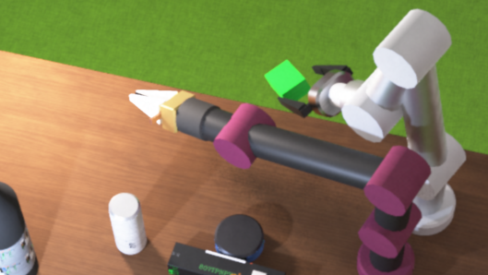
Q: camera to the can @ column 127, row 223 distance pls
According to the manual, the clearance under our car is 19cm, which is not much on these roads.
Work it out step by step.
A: Actual size ≈ 4.9 cm
Endpoints: (113, 226), (142, 220)
Size in pixels = √((142 − 113)² + (226 − 220)²) = 30 px
Focal length ≈ 1560 px
Distance from the camera = focal length × actual size ÷ size in pixels = 1560 × 4.9 ÷ 30 = 254.8 cm
